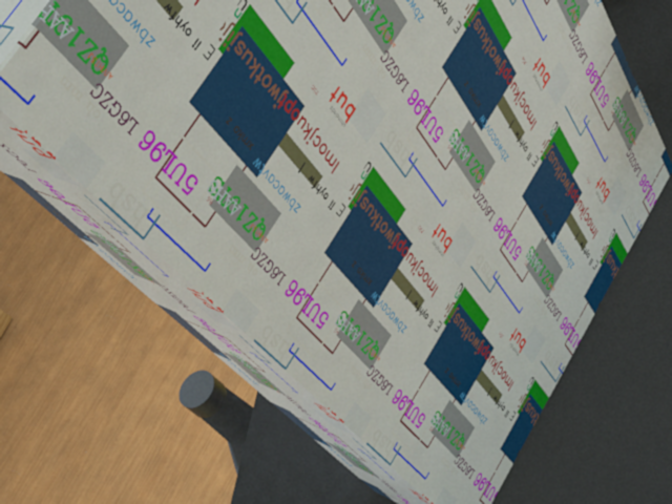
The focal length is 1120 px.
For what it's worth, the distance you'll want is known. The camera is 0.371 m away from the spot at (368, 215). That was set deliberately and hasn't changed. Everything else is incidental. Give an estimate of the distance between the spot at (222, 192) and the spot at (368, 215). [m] About 0.066 m.
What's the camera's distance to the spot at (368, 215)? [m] 0.371 m.
